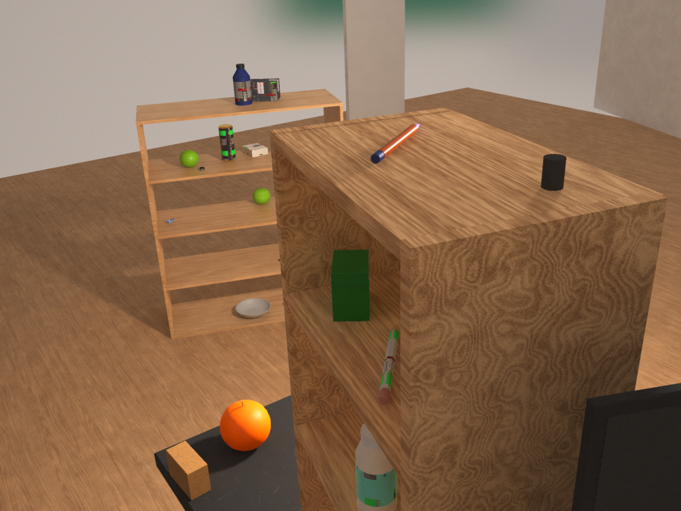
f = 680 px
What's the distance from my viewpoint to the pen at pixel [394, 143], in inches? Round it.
24 inches or so.
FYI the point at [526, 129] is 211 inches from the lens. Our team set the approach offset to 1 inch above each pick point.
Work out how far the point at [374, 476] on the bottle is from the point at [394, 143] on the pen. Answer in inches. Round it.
Straight line: 13 inches.
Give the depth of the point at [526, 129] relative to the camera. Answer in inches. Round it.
Using the given value, 211 inches.
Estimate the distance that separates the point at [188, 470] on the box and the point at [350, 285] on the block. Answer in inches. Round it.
19 inches
